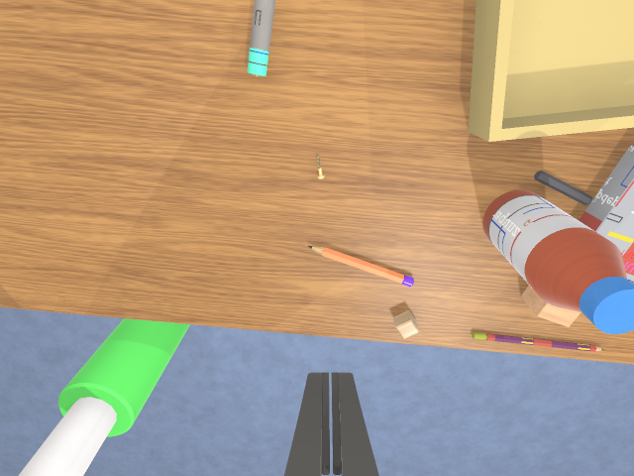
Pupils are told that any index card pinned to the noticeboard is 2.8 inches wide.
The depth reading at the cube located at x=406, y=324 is 14 inches.
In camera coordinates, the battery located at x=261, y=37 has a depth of 10.3 inches.
